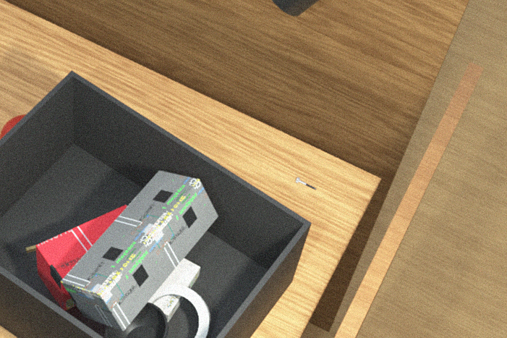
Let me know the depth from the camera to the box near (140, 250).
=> 4.6 ft
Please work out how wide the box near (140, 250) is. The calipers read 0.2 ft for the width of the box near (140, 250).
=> 0.2 ft
